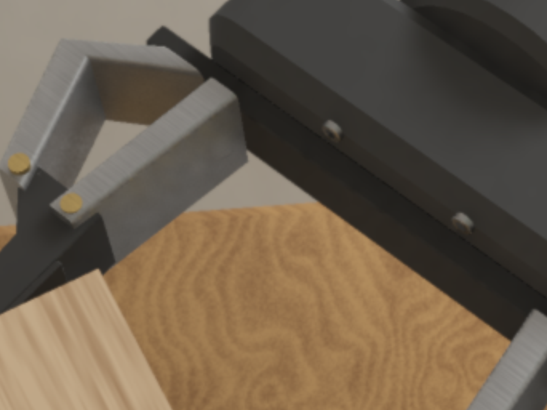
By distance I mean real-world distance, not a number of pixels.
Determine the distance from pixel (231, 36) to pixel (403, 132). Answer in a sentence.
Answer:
I'd say 0.044 meters.
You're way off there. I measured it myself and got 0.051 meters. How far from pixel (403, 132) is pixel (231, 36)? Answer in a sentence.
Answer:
It's 0.051 meters.
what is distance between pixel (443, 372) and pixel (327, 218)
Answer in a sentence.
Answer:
I get 0.136 meters.
